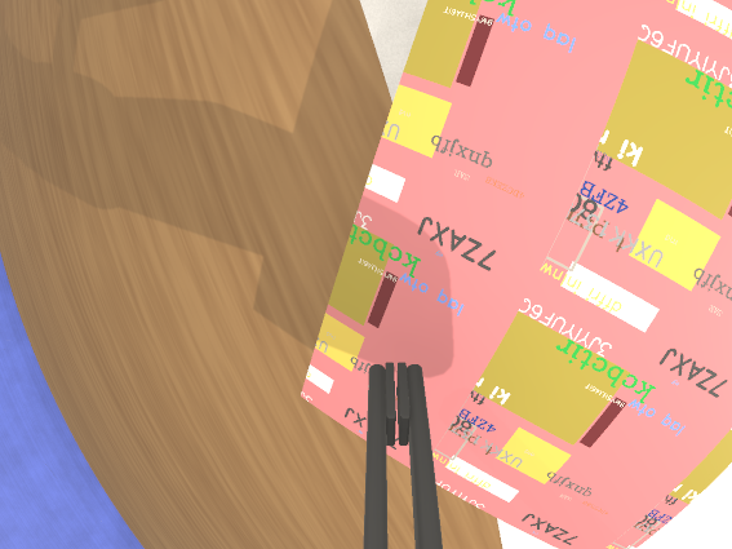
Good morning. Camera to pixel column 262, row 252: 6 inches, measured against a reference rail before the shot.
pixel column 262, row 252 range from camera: 6 inches
